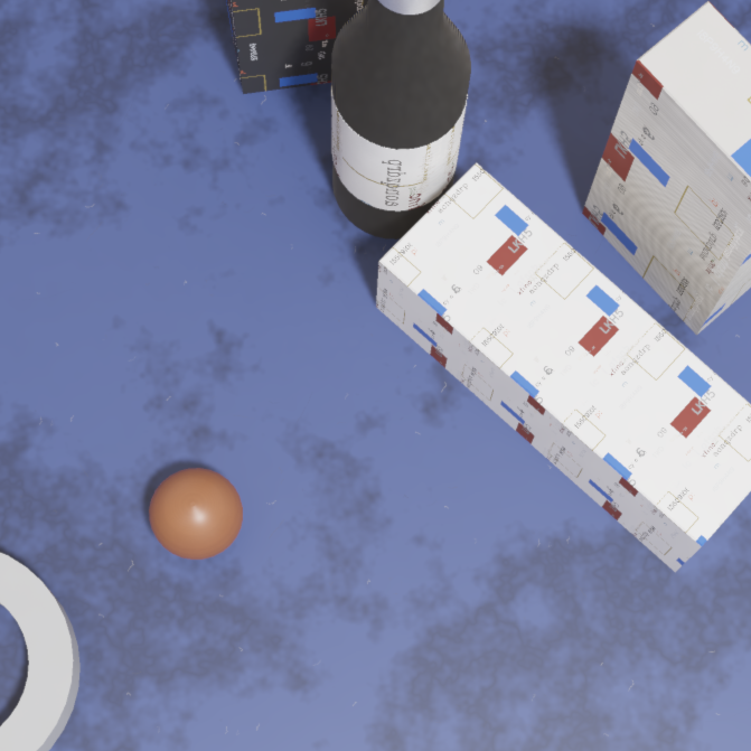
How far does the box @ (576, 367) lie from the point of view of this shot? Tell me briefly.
The distance from the camera to the box @ (576, 367) is 33.7 inches.
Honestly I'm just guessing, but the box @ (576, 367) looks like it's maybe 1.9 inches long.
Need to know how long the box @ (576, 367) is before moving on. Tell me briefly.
The span of the box @ (576, 367) along its longest direction is 7.8 inches.
